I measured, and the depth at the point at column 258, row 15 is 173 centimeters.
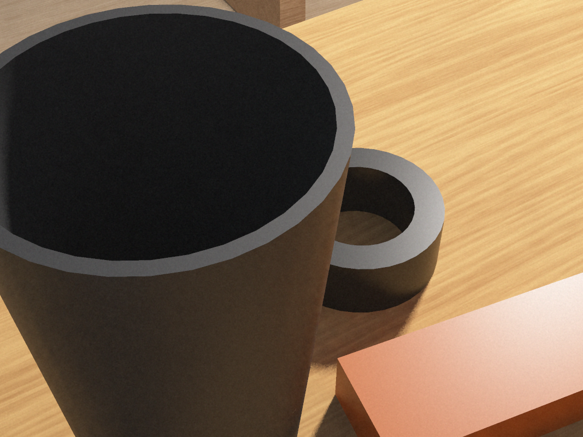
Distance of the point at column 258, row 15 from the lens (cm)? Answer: 173 cm
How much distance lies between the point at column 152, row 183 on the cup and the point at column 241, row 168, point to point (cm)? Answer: 2.1 cm
